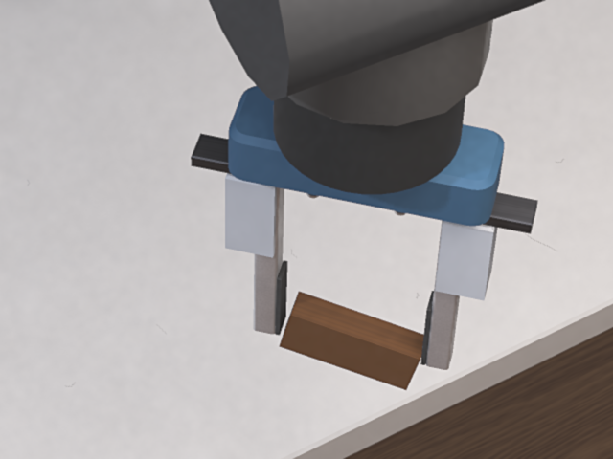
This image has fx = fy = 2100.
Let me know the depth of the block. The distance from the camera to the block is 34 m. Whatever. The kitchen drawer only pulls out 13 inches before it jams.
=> It looks closer to 34.2 inches, so I'd double-check that 34 m.
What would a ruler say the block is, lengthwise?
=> 2.2 inches
